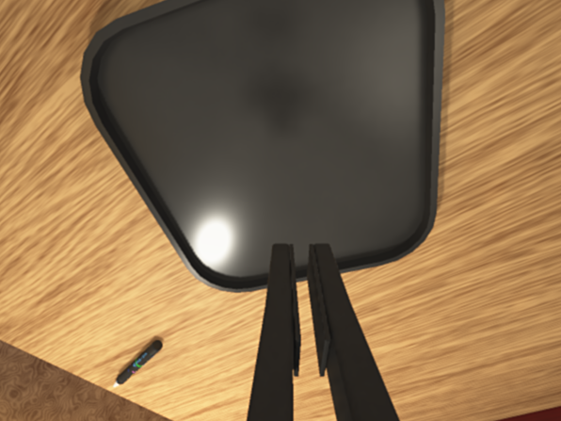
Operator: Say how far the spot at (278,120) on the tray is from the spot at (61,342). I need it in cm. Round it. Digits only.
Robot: 36
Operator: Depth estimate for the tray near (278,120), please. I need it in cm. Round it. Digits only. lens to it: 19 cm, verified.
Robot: 19
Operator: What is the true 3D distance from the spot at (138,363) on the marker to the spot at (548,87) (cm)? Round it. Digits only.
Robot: 48
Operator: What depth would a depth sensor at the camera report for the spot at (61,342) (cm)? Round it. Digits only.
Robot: 34
